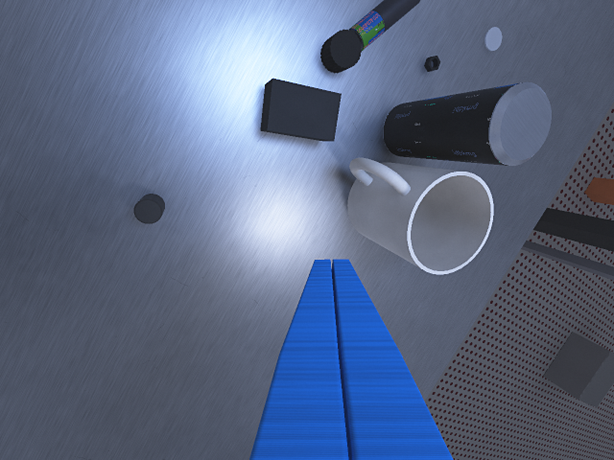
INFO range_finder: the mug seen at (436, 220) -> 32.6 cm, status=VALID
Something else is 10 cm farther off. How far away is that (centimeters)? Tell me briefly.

Going by the figure you gave, it's 42.6 cm.

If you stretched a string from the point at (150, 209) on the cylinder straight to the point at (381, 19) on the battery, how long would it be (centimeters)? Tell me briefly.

It comes to 25.8 cm.

